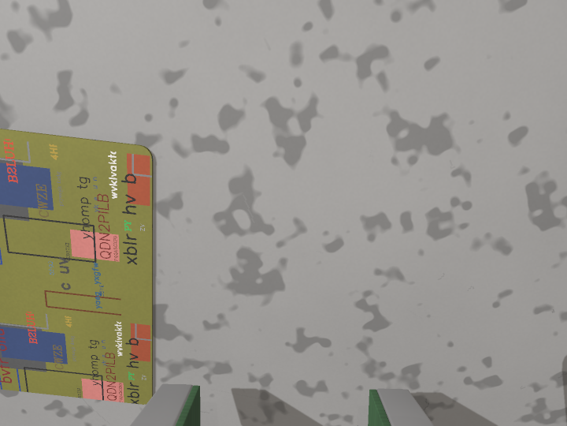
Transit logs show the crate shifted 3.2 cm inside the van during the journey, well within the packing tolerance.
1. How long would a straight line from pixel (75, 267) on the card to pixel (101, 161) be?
It's about 3.3 cm.
